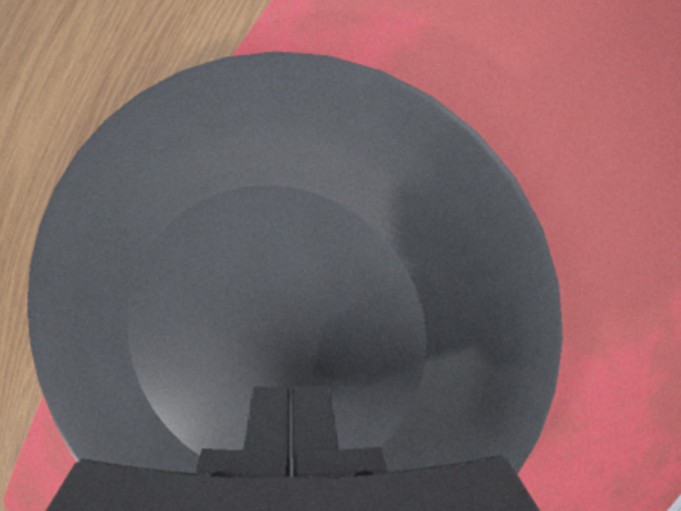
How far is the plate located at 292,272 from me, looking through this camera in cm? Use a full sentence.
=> The camera is separated from the plate located at 292,272 by 16.1 cm.
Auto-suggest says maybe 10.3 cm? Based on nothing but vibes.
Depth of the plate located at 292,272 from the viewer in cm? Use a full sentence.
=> In camera coordinates, the plate located at 292,272 has a depth of 16.1 cm.
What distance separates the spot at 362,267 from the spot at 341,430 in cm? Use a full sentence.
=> The spot at 362,267 and the spot at 341,430 are 6.8 cm apart.
